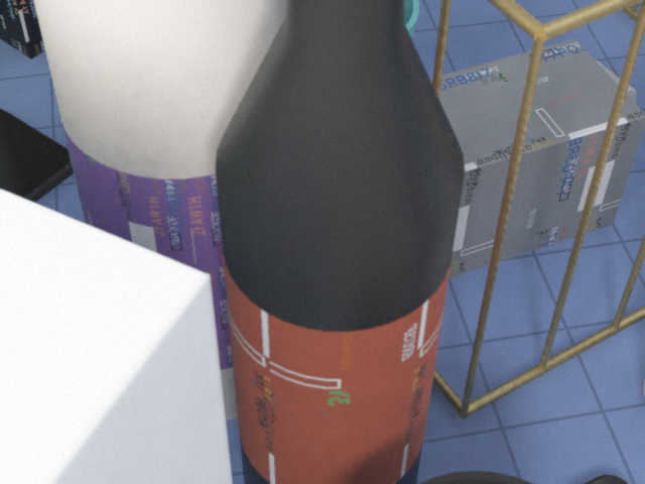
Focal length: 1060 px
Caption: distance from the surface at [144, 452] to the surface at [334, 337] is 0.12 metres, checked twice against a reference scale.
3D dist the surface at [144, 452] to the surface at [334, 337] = 0.12 metres
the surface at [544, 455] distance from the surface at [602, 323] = 0.06 metres
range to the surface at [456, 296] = 0.4 metres
